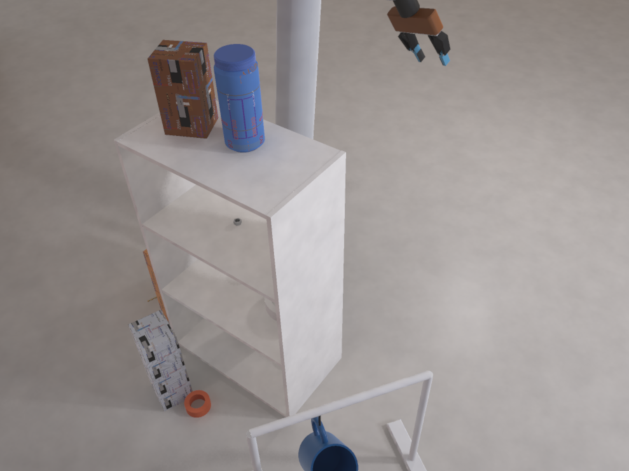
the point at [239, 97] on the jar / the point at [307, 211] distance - 192mm
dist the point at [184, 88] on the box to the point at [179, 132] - 85mm
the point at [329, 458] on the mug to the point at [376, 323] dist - 431mm
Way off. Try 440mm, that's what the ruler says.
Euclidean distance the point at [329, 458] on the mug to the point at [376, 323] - 440mm
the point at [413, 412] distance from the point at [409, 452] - 111mm
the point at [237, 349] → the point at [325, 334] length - 253mm
